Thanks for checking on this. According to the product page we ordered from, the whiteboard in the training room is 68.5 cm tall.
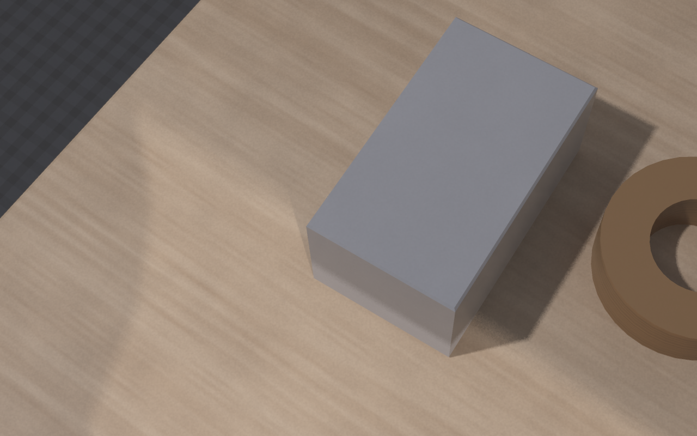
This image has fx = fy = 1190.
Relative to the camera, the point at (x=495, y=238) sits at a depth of 34.8 cm.
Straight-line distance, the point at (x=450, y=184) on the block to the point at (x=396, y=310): 4.3 cm.
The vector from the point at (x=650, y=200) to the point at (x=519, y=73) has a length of 5.8 cm.
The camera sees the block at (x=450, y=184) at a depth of 35.6 cm.
